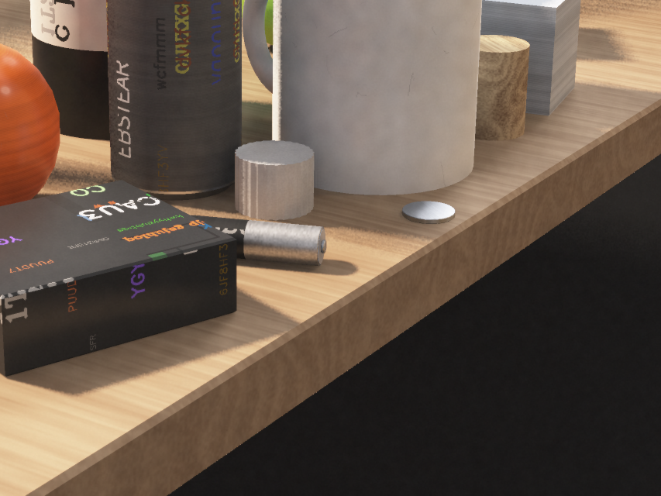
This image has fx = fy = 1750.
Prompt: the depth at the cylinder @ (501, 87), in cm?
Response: I'd say 76.7cm.

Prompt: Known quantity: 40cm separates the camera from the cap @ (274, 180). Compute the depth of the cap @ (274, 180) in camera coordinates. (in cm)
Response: You said it's 40cm.

